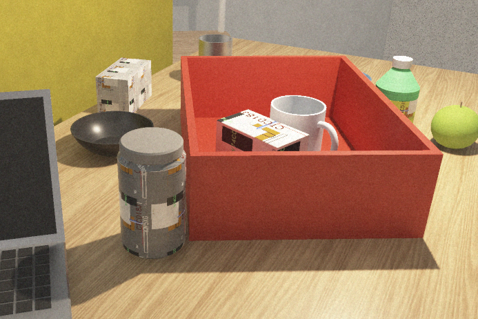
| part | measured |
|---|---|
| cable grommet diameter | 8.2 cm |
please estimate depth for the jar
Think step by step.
Actual size ≈ 15.5 cm
Edge pixels: (151, 127), (151, 258)
Apparent size = 258 − 127 = 131 px
Focal length ≈ 560 px
Depth = focal length × actual size ÷ apparent size = 560 × 15.5 ÷ 131 = 66.3 cm
